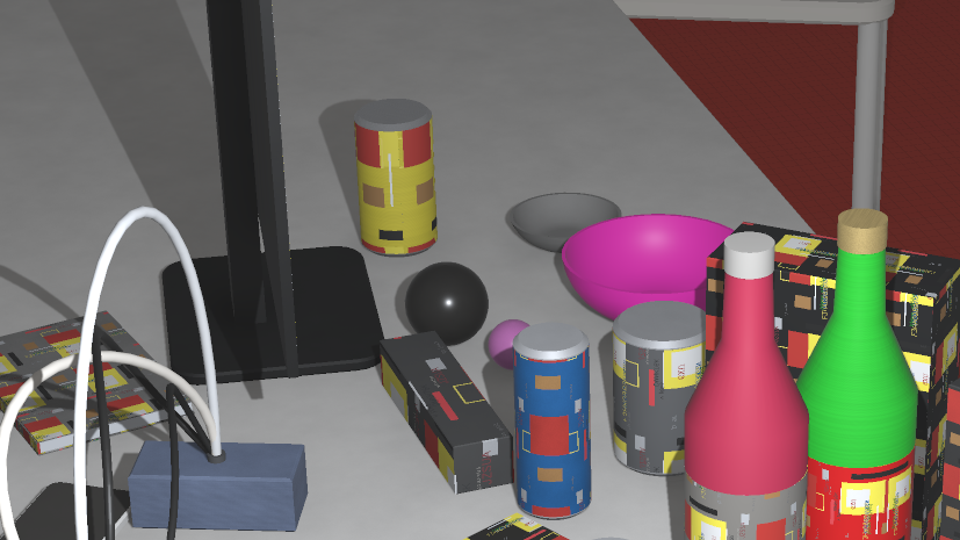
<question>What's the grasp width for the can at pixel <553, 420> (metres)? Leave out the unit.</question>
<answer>0.05</answer>
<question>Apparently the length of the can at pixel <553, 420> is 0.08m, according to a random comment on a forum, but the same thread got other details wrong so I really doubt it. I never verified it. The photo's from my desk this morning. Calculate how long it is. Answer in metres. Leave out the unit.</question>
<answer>0.14</answer>
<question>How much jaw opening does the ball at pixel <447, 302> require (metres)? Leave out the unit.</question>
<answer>0.06</answer>
